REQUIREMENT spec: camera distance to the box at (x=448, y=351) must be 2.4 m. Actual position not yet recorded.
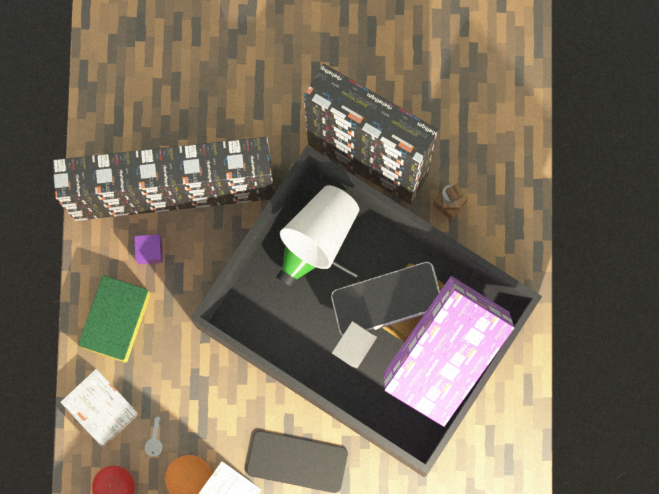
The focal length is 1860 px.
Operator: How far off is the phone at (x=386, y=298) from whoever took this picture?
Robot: 2.67 m
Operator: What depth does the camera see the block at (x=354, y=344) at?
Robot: 2.63 m
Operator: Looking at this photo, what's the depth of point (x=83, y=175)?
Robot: 2.6 m
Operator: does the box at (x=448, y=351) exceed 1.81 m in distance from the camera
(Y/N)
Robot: Y
